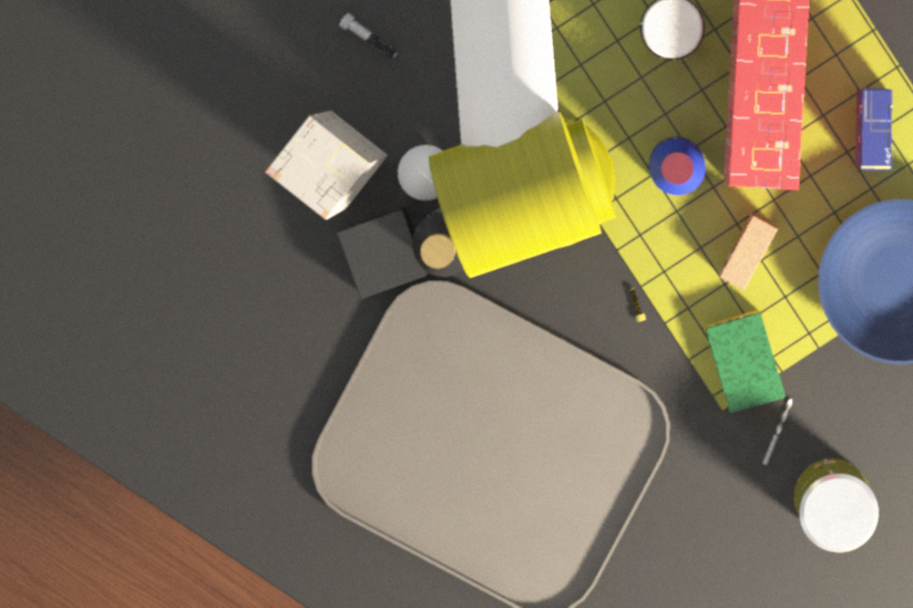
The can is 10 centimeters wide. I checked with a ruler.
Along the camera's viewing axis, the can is 386 centimeters out.
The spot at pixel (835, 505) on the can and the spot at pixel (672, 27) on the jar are 65 centimeters apart.
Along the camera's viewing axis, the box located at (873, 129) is 389 centimeters out.
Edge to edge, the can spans 10 centimeters.
